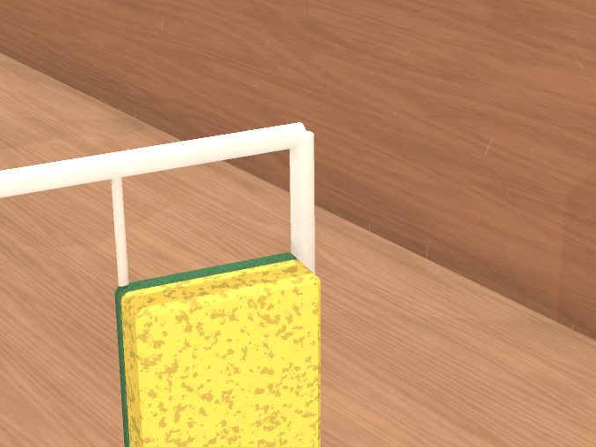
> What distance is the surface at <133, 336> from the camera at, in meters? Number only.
0.482
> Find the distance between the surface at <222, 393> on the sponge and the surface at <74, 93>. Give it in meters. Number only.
0.751
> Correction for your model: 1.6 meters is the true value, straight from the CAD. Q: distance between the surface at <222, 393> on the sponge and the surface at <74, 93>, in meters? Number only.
1.6
